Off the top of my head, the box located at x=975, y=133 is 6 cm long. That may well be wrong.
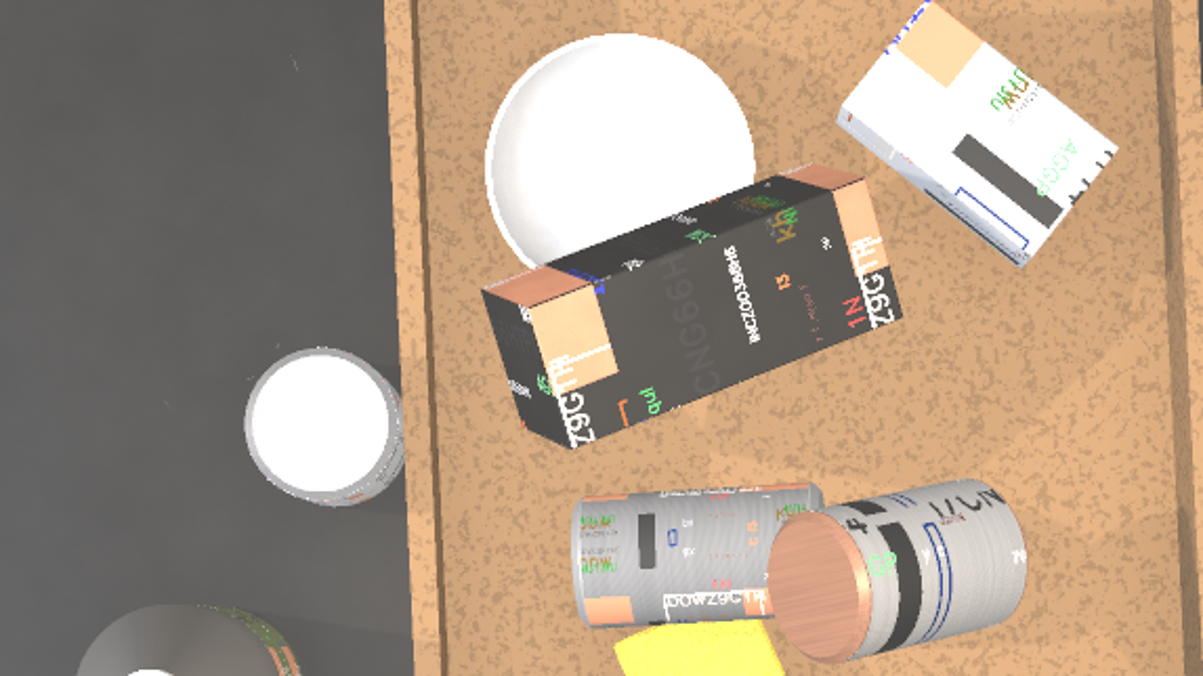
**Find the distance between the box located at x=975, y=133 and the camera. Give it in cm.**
204

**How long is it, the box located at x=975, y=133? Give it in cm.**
12

